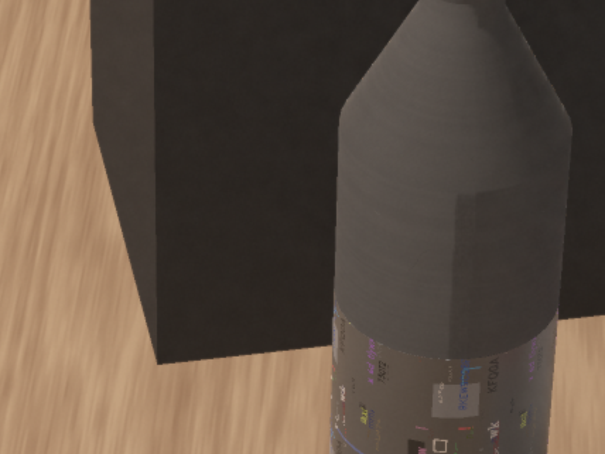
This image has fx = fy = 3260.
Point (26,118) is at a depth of 64.6 inches.
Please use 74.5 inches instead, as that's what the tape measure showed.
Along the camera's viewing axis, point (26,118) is 74.5 inches out.
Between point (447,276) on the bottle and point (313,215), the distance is 11 inches.
